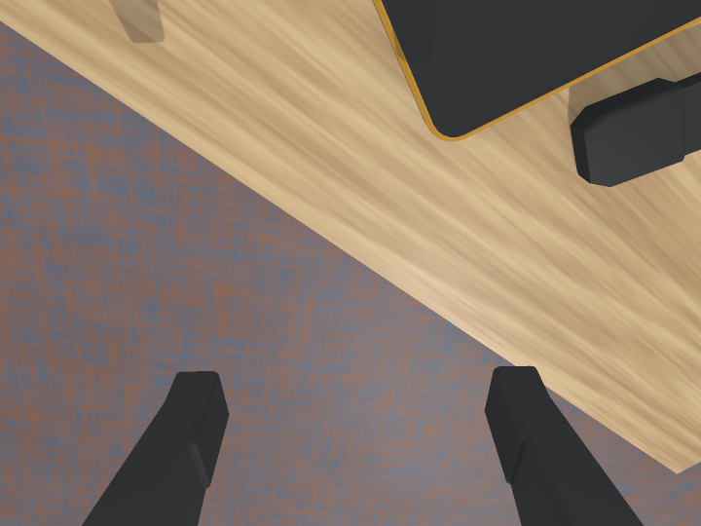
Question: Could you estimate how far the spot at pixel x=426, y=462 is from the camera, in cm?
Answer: 26.1 cm

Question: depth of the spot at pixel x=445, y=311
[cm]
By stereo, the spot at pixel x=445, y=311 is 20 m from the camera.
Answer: That 20 m doesn't fit this picture. I'd estimate 19.9 cm.

